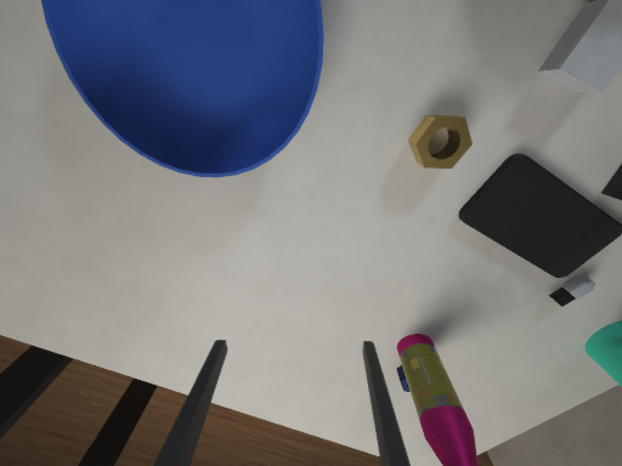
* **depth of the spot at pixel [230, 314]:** 0.326 metres.
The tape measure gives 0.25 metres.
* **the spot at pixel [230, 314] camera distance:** 0.25 metres.
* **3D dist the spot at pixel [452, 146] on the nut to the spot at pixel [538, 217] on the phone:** 0.091 metres.
